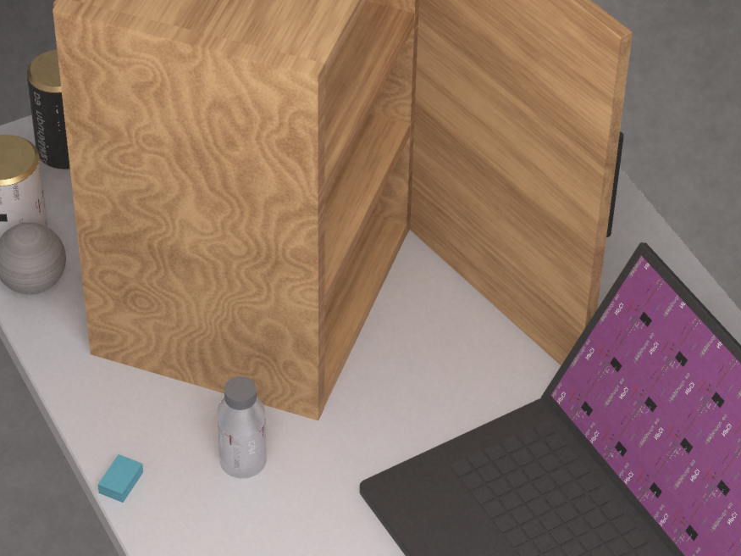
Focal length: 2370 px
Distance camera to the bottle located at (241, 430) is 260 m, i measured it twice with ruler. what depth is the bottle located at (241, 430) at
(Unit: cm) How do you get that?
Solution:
260 m can't be right, so I'll go by the picture.
Real span ≈ 4.5 cm
Edges: (217, 428), (265, 426)
Apparent span = √((265 - 217)² + (428 - 426)²) = 48 px
Distance = focal length × real span / apparent span = 2370 × 4.5 / 48 = 222.2 cm
